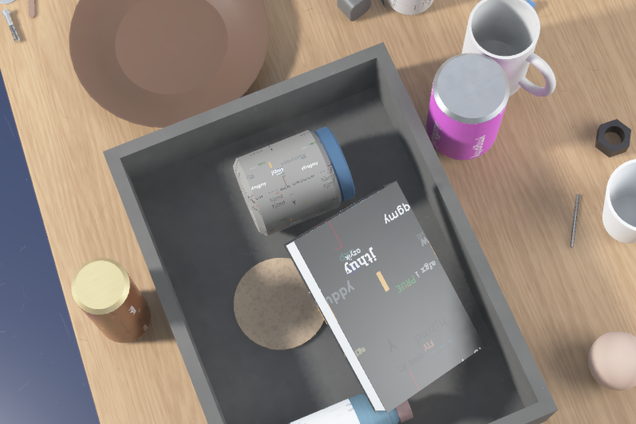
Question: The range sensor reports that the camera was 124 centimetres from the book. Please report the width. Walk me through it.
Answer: Distance = 124.0 cm (from the question)
Opposite edges: (329, 329), (442, 268)
Apparent size = sqrt((442 - 329)^2 + (329 - 268)^2) = 128 px
Focal length ≈ 1240 px
Physical size = distance * apparent size / focal length = 124.0 * 128 / 1240 = 12.8 cm
